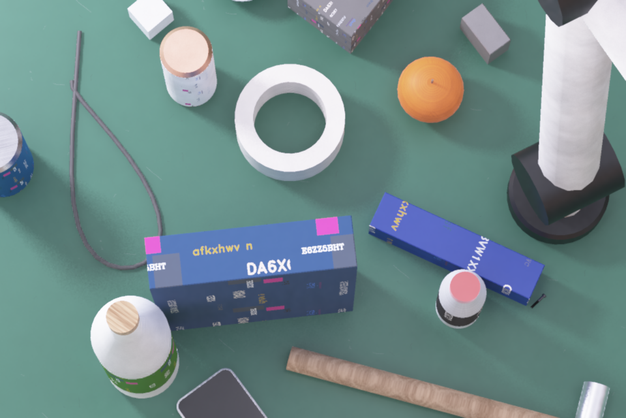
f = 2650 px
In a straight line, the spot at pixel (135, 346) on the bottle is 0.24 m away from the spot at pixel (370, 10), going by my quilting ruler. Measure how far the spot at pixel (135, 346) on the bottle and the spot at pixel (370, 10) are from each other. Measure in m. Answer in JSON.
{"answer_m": 0.24}
